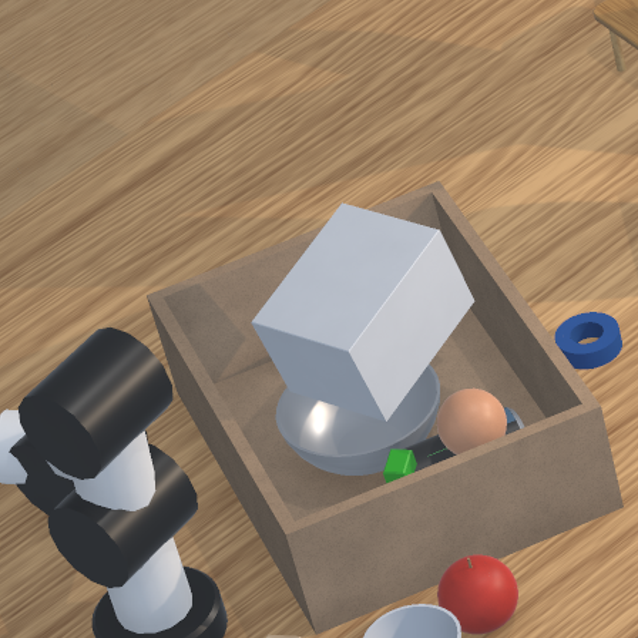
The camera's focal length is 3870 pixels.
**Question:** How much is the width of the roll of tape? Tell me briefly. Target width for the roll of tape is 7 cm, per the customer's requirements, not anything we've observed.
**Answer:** About 6 cm across.

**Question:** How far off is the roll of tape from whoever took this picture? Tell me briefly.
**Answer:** It's roughly 367 cm from the lens.

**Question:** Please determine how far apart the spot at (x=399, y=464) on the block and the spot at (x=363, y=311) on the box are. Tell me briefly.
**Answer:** Roughly 14 cm.

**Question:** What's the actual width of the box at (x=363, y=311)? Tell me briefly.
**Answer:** roughly 15 cm

